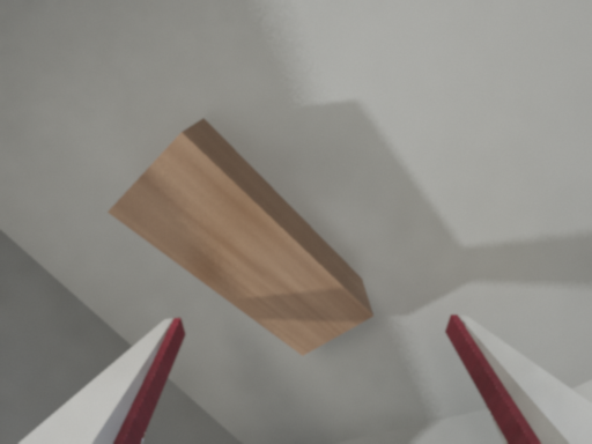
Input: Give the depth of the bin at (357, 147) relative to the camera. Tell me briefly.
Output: It's roughly 9 centimetres from the lens.
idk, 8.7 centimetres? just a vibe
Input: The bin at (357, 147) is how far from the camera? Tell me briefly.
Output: 9 centimetres, roughly.
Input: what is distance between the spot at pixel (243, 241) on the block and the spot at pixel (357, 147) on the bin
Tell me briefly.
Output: ~4.6 centimetres
